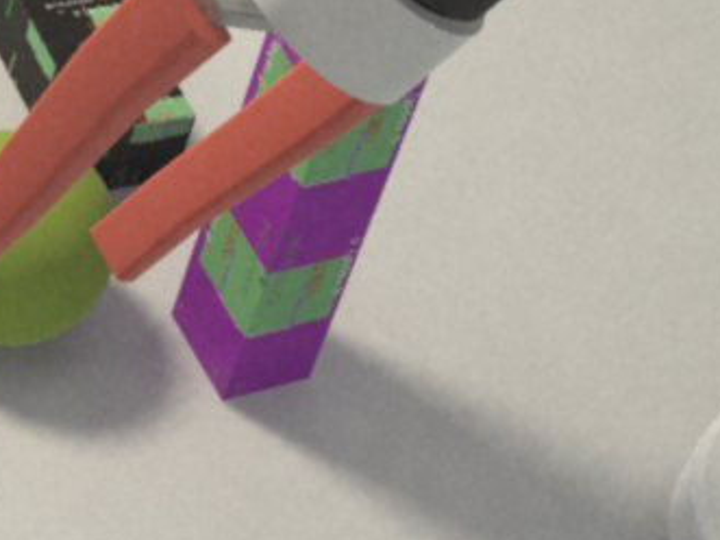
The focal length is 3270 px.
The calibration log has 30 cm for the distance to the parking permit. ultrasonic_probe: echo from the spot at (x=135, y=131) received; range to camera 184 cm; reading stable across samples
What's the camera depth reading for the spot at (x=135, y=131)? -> 184 cm.
